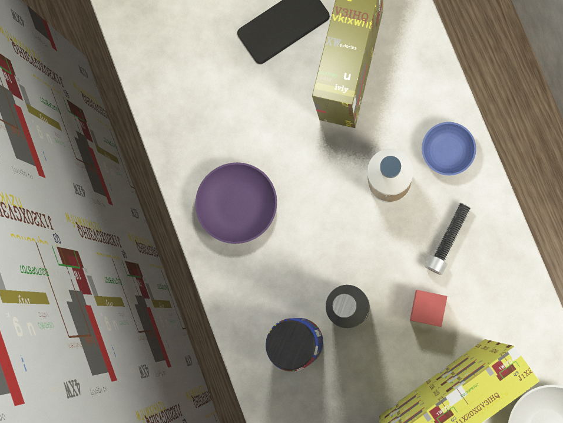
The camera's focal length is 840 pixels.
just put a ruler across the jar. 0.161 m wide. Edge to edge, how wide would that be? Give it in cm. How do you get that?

Actual span: about 16.1 cm (as stated)
No estimate is needed, so the answer is 16.1 cm.
